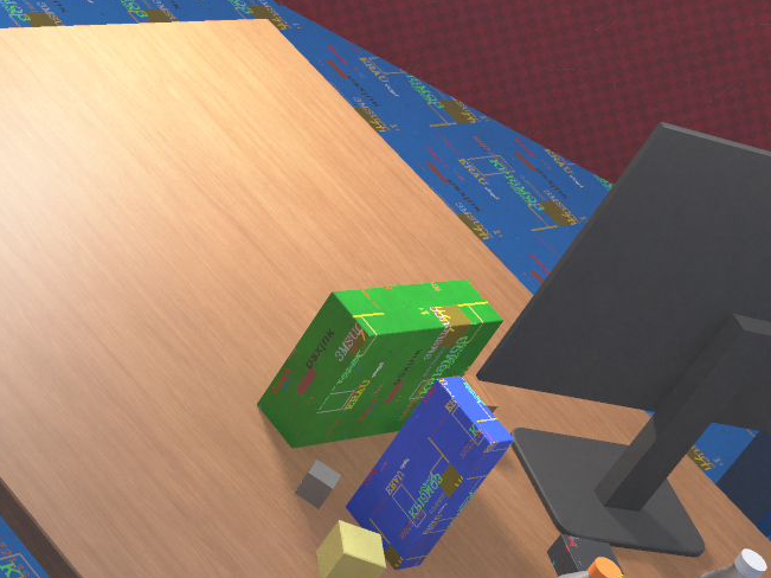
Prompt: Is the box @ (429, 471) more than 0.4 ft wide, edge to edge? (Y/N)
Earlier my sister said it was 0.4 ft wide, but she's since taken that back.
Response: N

